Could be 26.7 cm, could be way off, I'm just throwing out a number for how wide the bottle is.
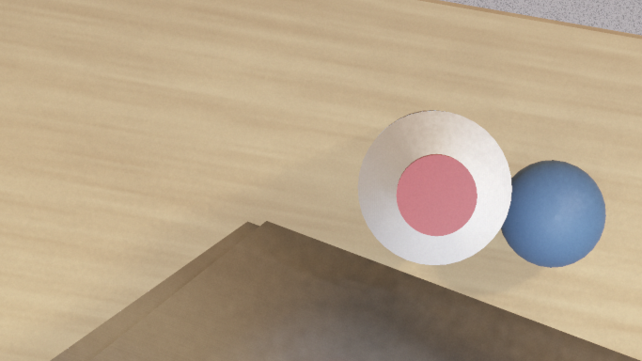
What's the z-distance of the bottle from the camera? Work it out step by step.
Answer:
Actual size ≈ 6.1 cm
Endpoints: (366, 154), (503, 222)
Size in the image = √((503 − 366)² + (222 − 154)²) = 153 px
Focal length ≈ 1460 px
Depth = focal length × actual size / size in the image = 1460 × 6.1 / 153 = 58.2 cm
